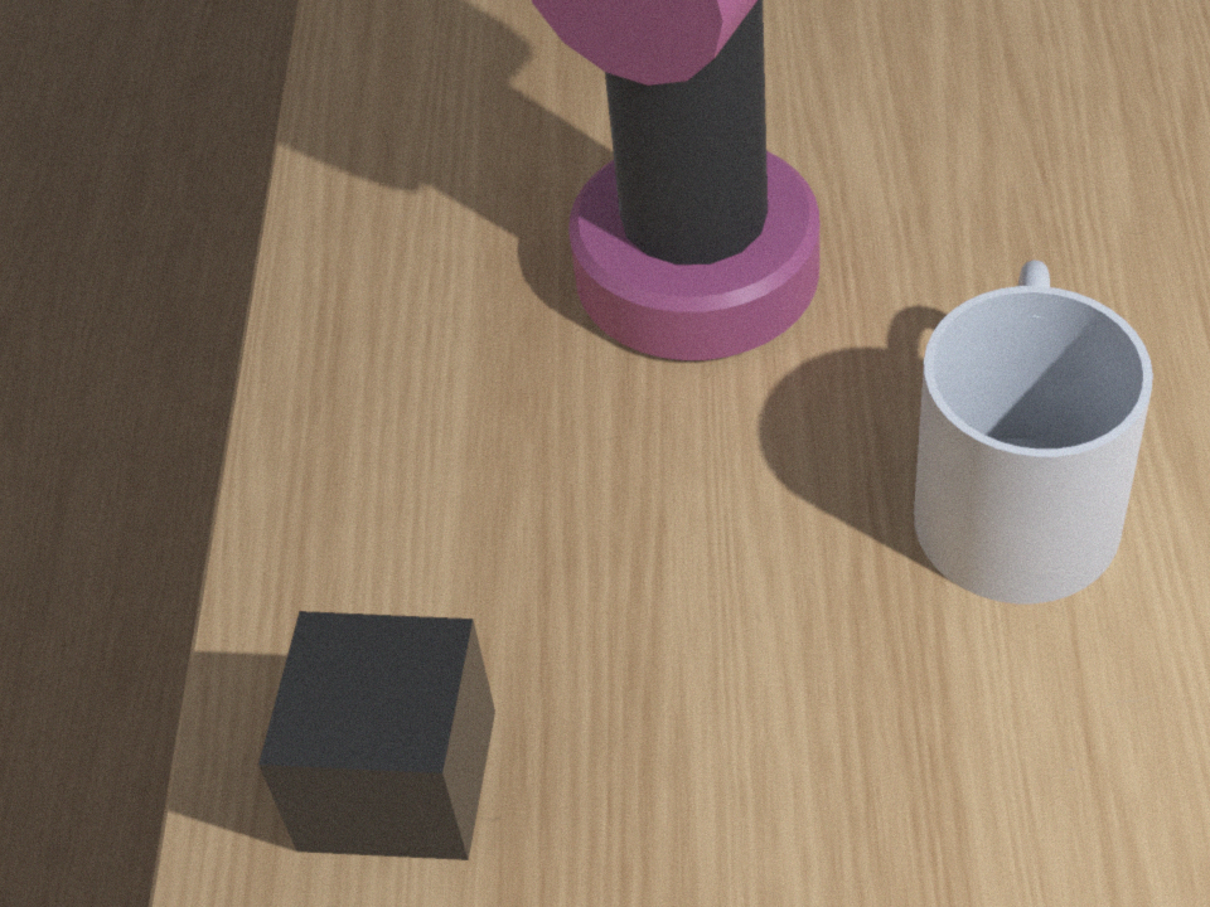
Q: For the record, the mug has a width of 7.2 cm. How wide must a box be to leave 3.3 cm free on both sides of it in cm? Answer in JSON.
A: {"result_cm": 13.8}
